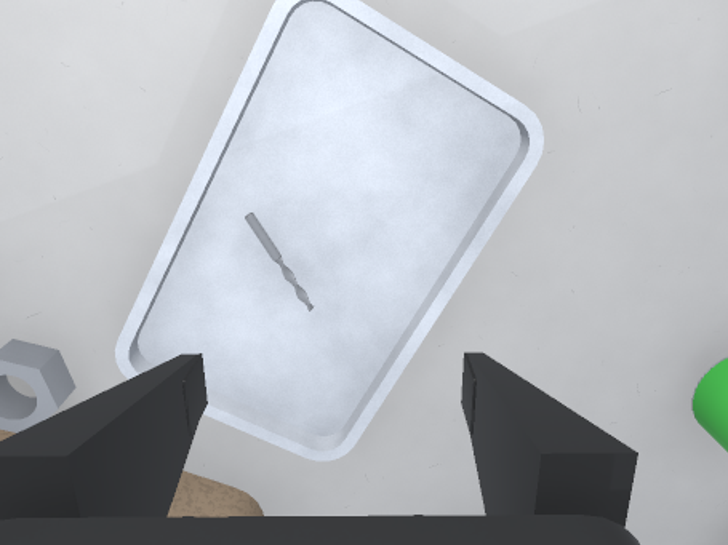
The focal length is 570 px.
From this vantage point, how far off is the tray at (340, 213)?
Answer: 26.9 cm
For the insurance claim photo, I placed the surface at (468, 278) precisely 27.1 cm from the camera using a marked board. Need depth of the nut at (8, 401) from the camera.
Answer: 27.4 cm
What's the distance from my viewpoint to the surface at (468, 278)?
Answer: 27.1 cm
